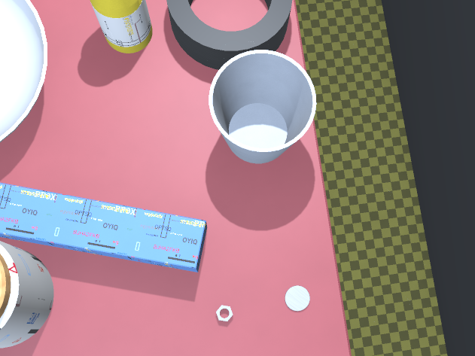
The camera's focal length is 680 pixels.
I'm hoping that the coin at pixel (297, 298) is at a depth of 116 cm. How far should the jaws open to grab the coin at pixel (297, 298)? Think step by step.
Depth: about 60.2 cm
Edge pixels: (284, 298), (309, 298)
Span in the image = 309 - 284 = 25 px
Physical span = depth * span in the image / focal length = 60.2 * 25 / 680 = 2.2 cm
